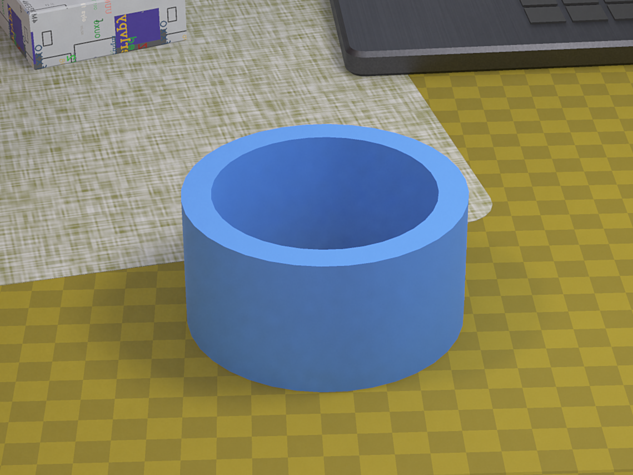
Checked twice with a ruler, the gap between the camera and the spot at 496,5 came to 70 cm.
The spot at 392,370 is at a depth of 50.2 cm.
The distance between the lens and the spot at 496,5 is 70 cm.
